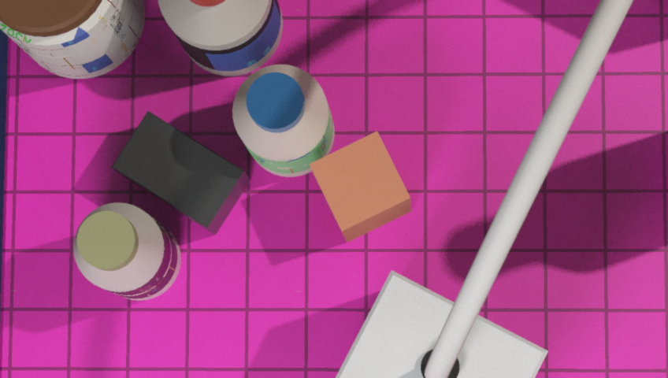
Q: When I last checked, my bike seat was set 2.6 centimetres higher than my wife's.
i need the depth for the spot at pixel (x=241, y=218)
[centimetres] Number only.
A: 105.9
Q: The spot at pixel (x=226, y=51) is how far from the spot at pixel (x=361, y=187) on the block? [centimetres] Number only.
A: 10.4
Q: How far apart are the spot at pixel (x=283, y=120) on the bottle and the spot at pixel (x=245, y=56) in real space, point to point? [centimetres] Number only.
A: 8.4
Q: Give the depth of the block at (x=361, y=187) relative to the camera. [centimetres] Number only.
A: 99.3
